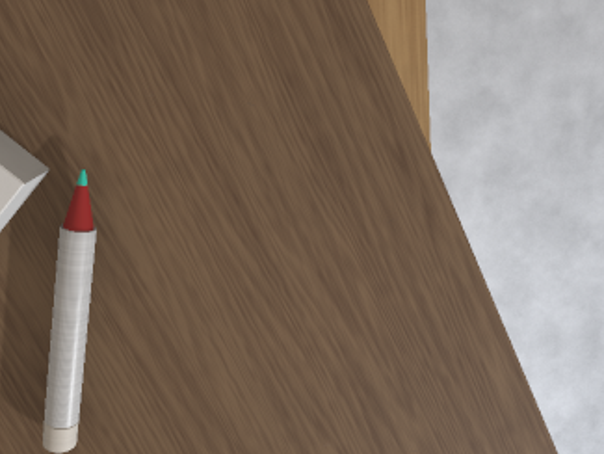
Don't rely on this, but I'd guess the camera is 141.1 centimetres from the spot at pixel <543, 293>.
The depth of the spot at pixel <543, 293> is 102 centimetres.
